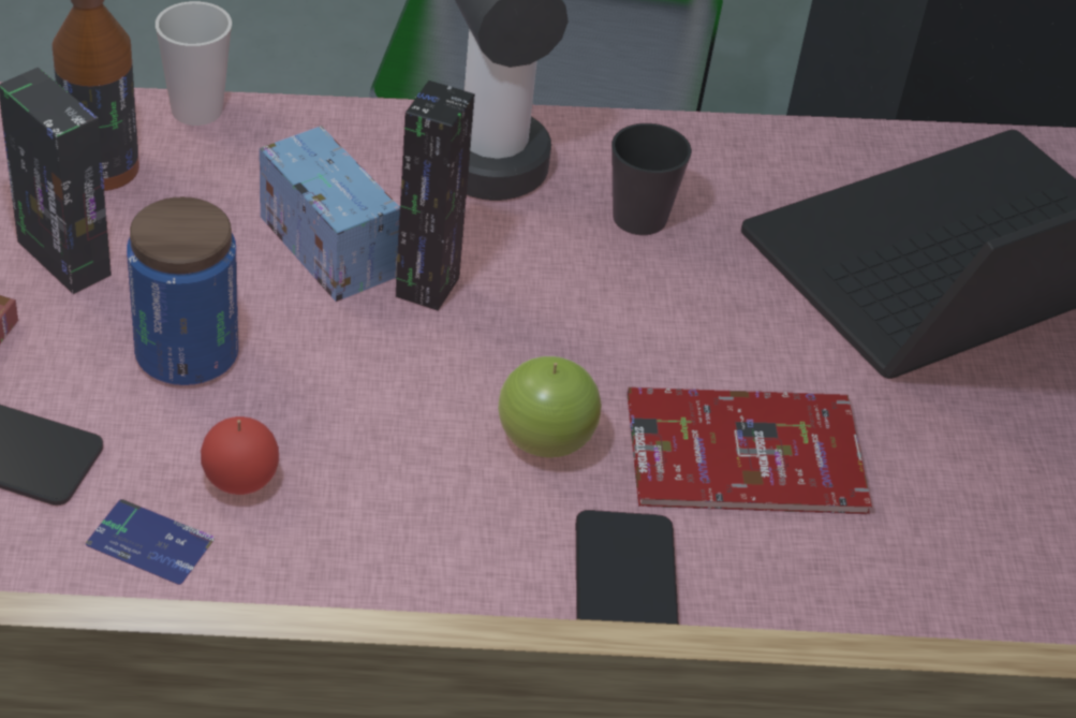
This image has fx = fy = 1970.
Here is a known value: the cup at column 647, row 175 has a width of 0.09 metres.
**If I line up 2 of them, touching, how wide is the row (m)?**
0.18 metres

